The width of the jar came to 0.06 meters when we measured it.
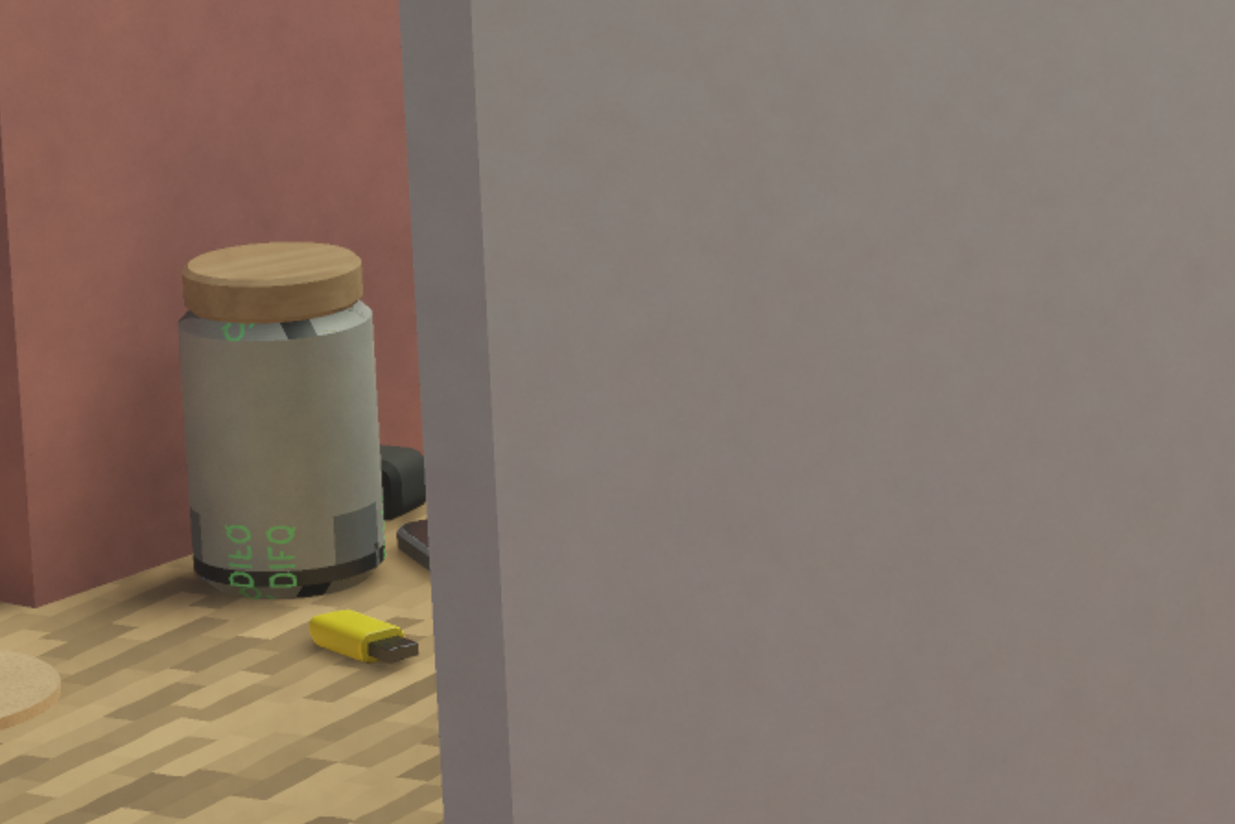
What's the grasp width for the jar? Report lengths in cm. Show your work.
True size = 6.0 cm (from the question)
Answer: 6.0 cm
